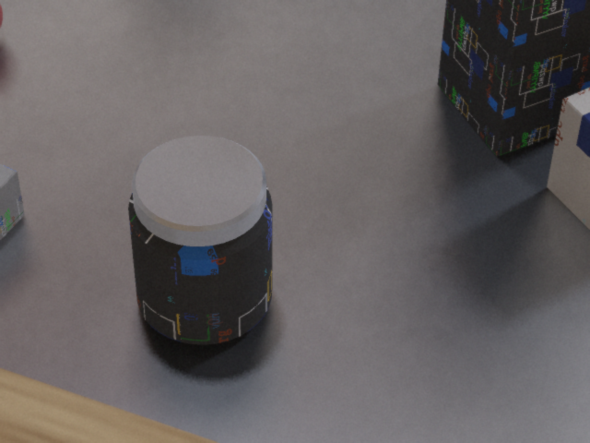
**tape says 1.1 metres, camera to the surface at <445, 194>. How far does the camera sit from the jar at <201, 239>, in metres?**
approx. 0.929 metres

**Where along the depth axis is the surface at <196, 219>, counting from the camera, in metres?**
approx. 0.927 metres

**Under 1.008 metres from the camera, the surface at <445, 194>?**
no

